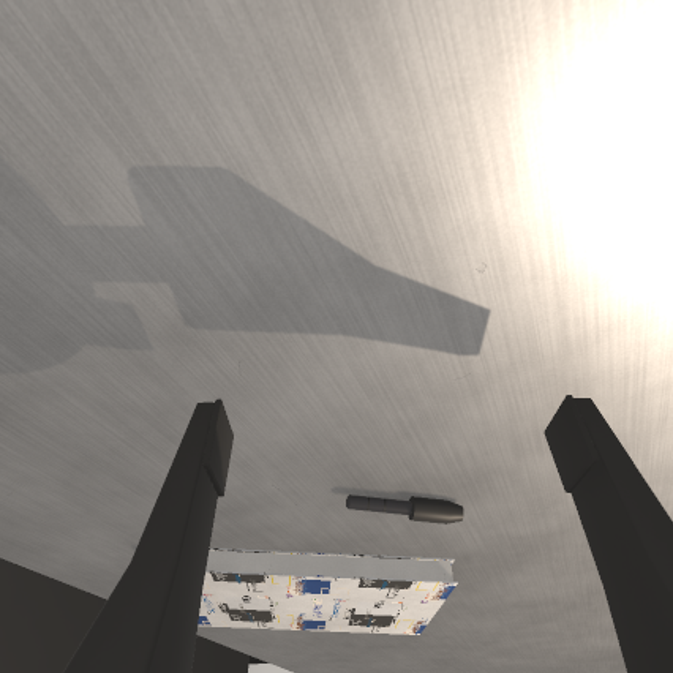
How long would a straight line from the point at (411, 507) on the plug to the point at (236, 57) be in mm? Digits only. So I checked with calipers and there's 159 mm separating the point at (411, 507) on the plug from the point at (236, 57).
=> 159
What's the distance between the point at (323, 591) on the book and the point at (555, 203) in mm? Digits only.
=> 221
